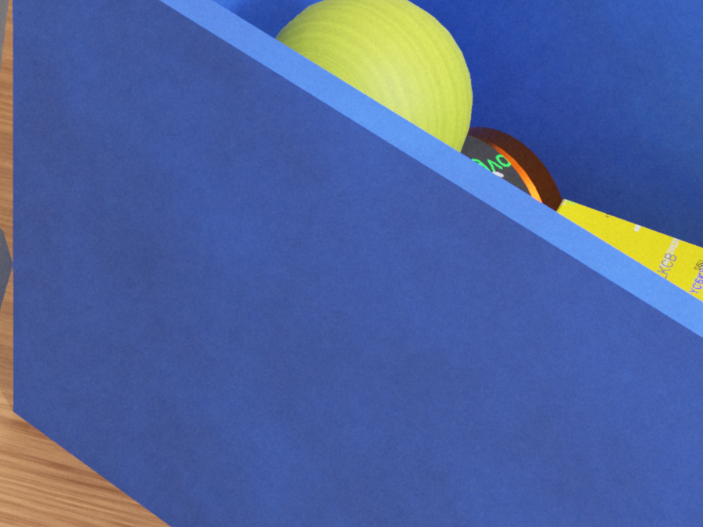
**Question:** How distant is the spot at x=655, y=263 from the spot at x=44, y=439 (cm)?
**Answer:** 22 cm.

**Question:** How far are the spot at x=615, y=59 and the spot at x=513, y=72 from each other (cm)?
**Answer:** 5 cm.

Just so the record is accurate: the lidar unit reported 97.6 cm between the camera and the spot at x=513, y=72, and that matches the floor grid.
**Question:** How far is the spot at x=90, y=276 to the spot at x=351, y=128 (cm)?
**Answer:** 15.8 cm.

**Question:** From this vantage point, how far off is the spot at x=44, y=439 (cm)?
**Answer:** 94.1 cm.

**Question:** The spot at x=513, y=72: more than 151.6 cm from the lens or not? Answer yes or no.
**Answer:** No.

